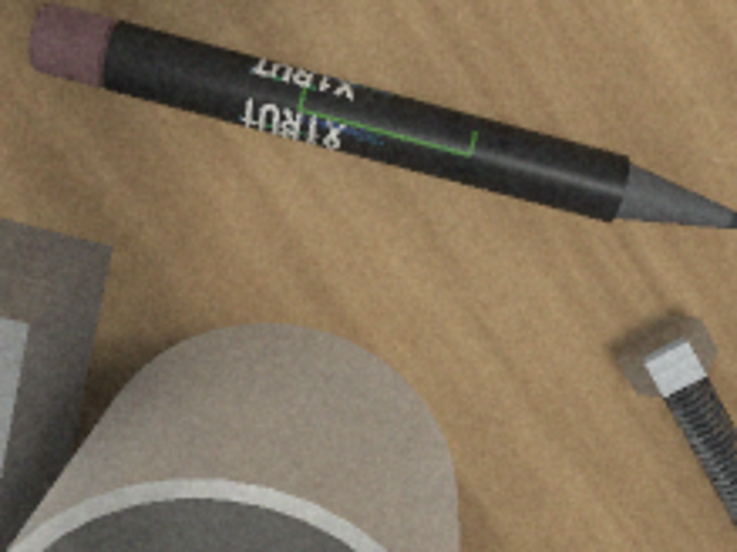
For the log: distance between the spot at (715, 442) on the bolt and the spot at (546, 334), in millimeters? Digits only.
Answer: 39
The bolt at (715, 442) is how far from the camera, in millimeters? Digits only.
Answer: 238
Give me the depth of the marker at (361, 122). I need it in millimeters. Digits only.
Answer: 224
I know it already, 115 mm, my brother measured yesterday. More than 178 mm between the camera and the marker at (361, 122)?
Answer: No.
